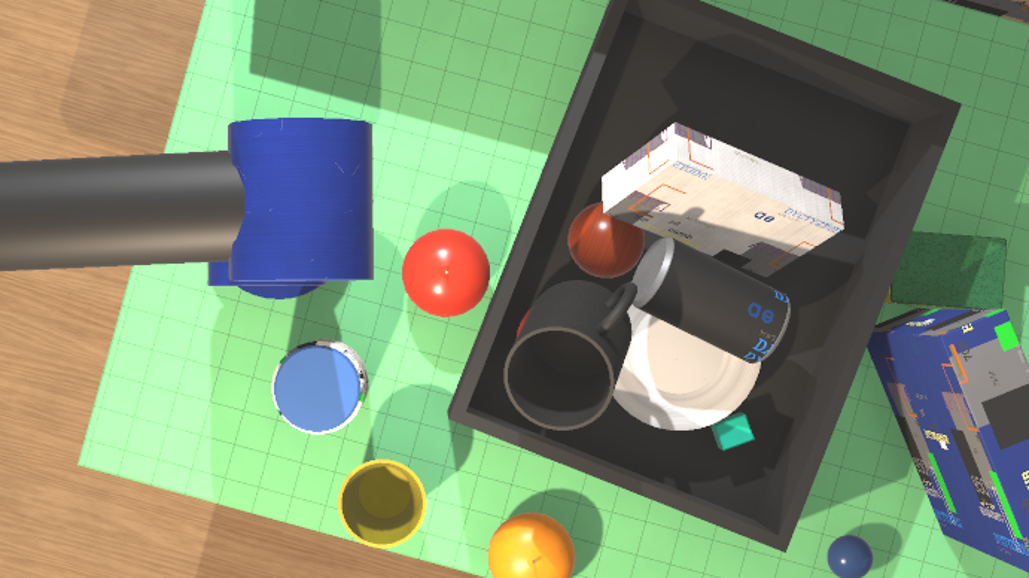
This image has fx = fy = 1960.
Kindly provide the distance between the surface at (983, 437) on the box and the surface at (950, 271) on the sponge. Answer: Looks like 0.27 metres.
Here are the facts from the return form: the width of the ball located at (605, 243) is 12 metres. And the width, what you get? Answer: About 0.07 metres, going by the photo. Is 12 metres a typo?
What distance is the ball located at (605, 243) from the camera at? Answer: It's 1.67 metres away.
